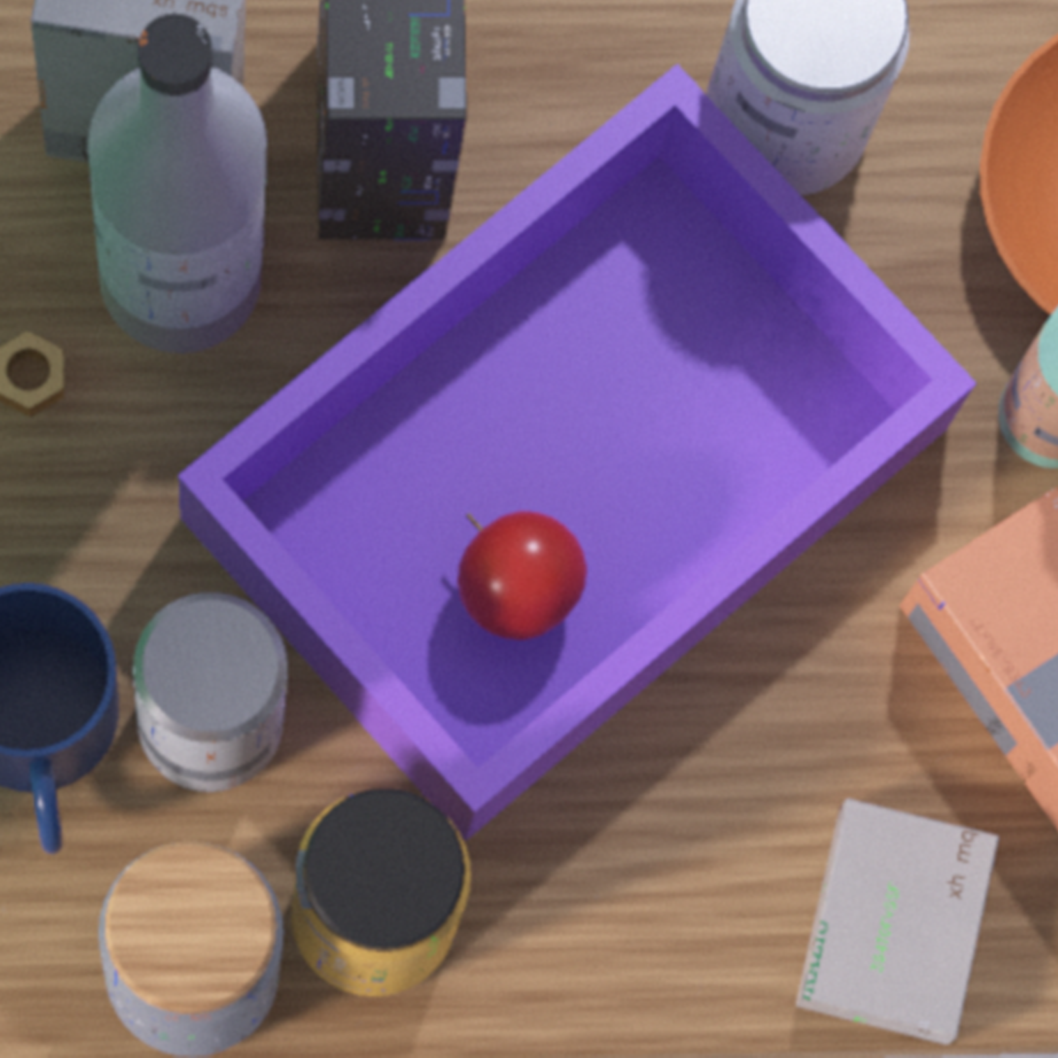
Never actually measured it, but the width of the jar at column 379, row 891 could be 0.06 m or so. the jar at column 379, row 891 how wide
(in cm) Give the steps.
Depth: about 177.0 cm
Endpoints: (297, 864), (460, 919)
Span in the image = sqrt((460 - 297)^2 + (919 - 864)^2) = 172 px
Focal length: about 4200 px
Physical span = depth * span in the image / focal length = 177.0 * 172 / 4200 = 7.2 cm
